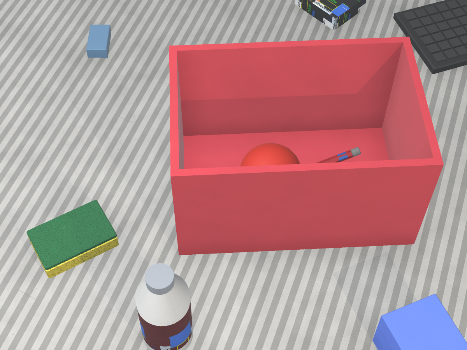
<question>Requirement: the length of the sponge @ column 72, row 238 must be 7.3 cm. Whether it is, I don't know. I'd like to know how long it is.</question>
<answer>9.6 cm</answer>
